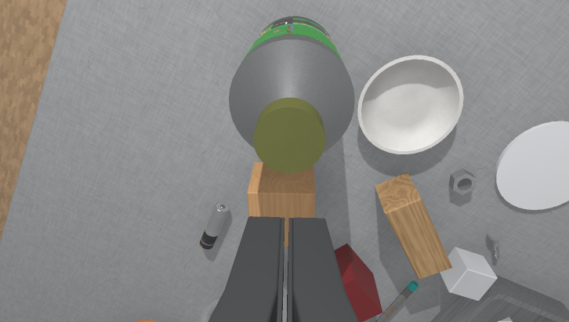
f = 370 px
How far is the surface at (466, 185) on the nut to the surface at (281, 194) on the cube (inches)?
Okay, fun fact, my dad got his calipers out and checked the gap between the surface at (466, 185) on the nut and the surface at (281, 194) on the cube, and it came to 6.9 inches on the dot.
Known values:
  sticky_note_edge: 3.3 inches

6.9 inches

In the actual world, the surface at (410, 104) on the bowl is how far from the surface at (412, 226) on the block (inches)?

4 inches

